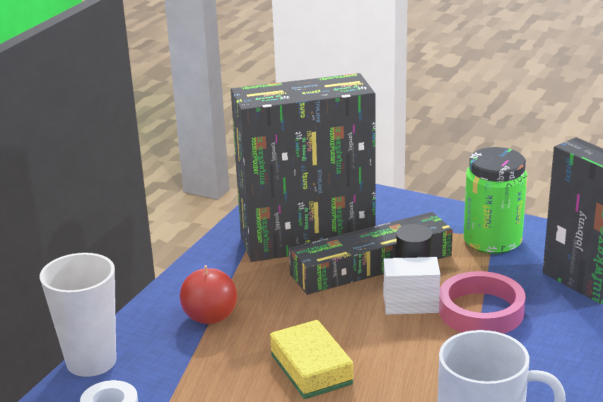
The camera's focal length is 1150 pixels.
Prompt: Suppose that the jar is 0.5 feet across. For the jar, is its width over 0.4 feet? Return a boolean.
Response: true

